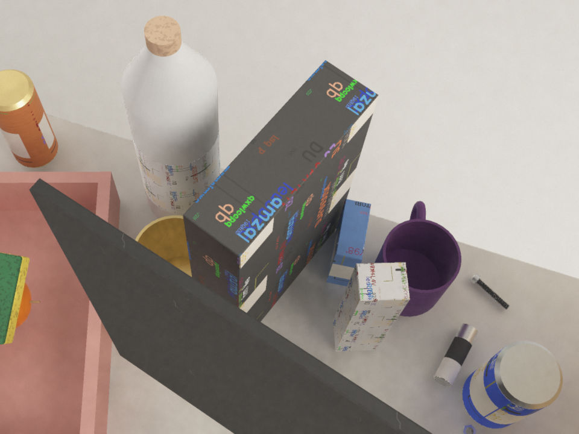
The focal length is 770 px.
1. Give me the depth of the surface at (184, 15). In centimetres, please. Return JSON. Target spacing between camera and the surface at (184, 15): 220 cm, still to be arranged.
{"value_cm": 182.8}
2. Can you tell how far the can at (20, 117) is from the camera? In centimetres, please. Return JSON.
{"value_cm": 82}
